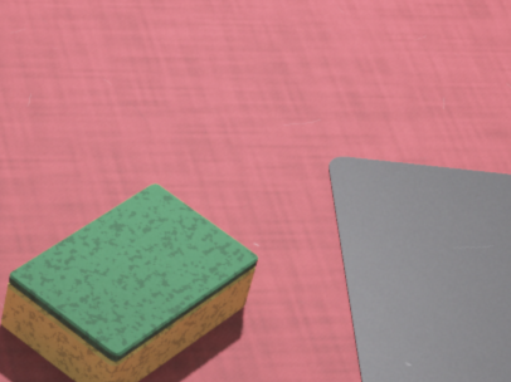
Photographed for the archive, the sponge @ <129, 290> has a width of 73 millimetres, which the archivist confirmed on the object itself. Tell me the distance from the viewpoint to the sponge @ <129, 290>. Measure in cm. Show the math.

True size = 7.3 cm (as stated)
Edge pixels: (84, 226), (174, 353)
Size in the image = sqrt((174 - 84)^2 + (353 - 226)^2) = 156 px
Focal length ≈ 2330 px
Distance from the camera = focal length * true size / size in the image = 2330 * 7.3 / 156 = 109.0 cm
